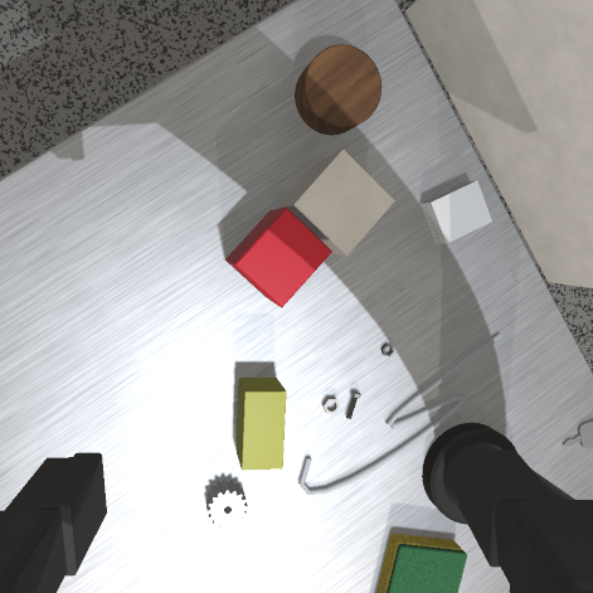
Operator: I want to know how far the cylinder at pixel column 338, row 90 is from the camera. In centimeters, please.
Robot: 42.4 centimetres.
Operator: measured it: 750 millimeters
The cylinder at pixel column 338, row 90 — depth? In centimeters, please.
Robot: 75 centimetres.
